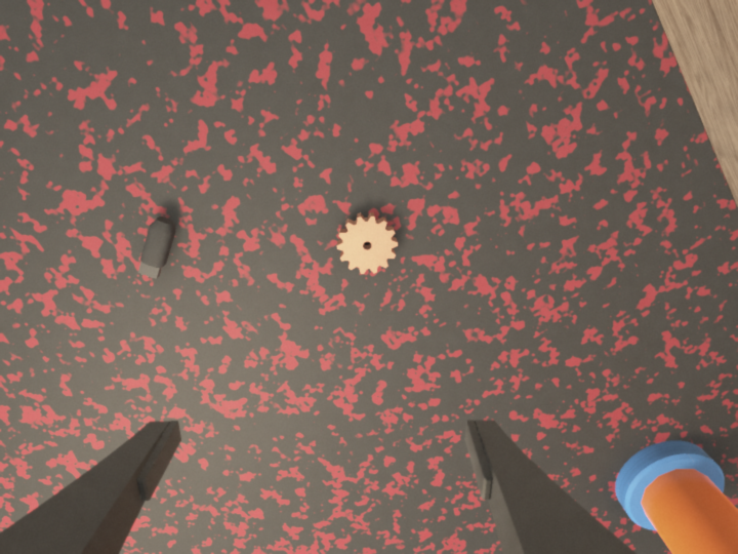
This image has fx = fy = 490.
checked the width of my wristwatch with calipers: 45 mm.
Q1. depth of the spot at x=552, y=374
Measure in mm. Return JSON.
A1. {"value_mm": 411}

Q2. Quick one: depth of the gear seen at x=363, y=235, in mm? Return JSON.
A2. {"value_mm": 349}

